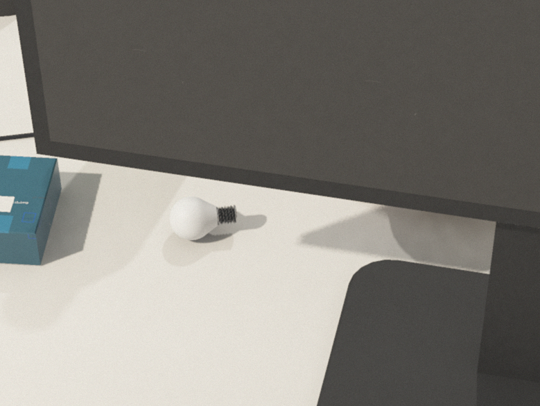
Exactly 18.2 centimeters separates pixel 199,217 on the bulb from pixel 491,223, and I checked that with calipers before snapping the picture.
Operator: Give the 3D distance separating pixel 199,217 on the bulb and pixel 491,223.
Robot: 18.2 centimeters
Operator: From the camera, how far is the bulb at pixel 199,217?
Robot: approx. 93.2 centimeters
